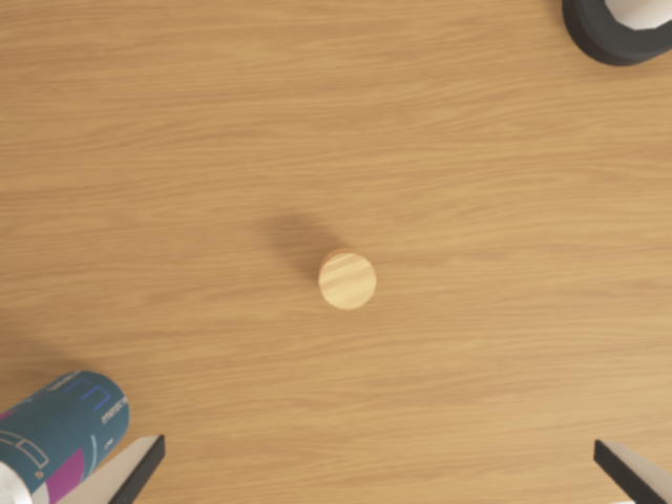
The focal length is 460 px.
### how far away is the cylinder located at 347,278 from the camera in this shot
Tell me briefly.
Looks like 304 millimetres.

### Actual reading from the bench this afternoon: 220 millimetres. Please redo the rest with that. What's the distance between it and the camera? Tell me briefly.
According to the information above, 220 millimetres.

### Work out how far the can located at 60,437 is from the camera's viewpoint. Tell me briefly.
192 millimetres from the camera.

